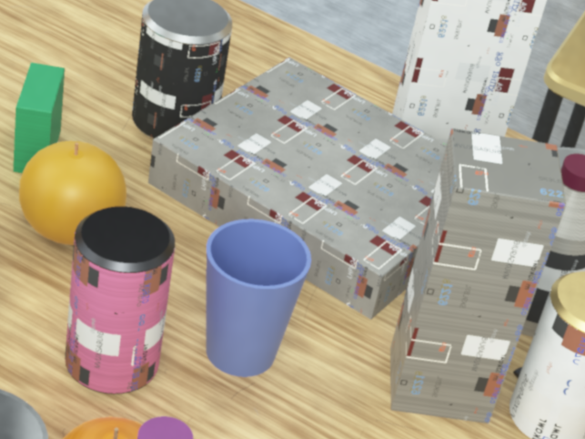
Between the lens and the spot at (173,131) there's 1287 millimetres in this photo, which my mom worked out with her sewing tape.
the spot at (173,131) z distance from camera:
1287 millimetres
